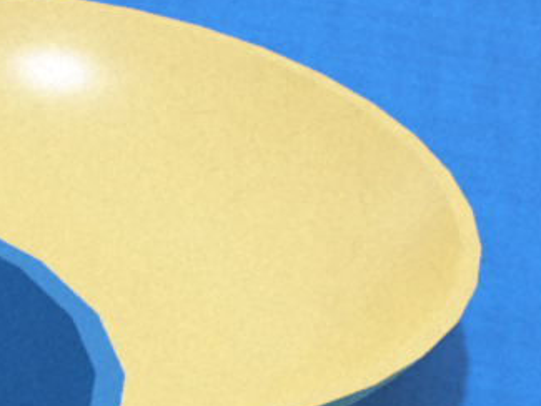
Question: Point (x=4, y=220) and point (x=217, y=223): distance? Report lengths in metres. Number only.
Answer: 0.035

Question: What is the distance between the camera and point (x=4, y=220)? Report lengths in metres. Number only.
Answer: 0.521

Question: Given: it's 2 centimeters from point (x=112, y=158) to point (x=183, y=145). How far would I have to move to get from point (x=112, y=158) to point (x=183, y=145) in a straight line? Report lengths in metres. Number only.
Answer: 0.02

